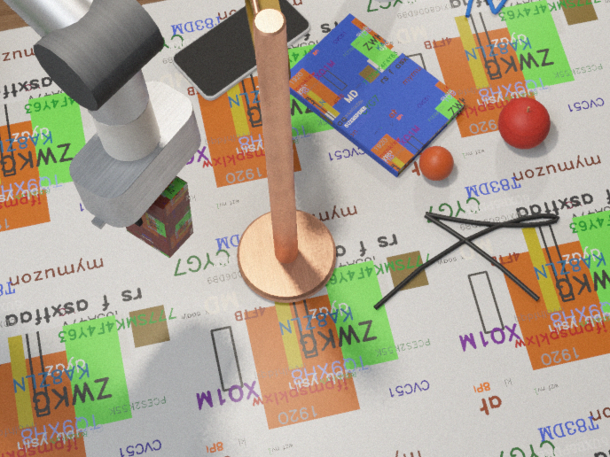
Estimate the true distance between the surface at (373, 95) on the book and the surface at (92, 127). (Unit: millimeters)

Going straight from the surface at (373, 95) on the book to the surface at (92, 127) covers 330 mm.

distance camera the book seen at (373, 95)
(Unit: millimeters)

The z-distance from the camera to the book seen at (373, 95) is 1518 mm.

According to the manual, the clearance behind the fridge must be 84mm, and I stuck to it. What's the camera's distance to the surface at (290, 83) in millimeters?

The surface at (290, 83) is at a depth of 1526 mm.

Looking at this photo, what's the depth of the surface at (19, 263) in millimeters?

The surface at (19, 263) sits 1455 mm from the camera.

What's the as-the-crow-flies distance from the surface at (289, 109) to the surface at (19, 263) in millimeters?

Between the surface at (289, 109) and the surface at (19, 263), the distance is 463 mm.

